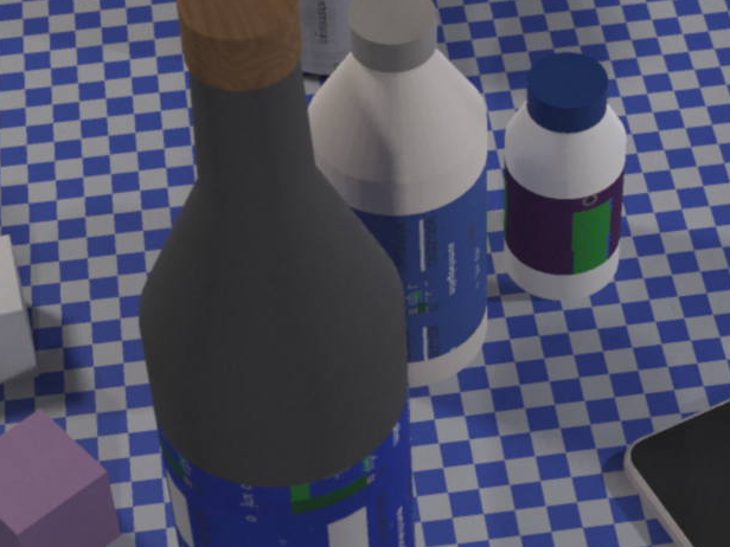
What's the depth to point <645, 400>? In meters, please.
roughly 0.845 meters
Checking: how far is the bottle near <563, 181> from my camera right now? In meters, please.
roughly 0.831 meters
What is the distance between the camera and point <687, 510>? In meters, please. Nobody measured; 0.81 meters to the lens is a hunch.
roughly 0.801 meters
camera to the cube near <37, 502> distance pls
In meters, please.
roughly 0.777 meters
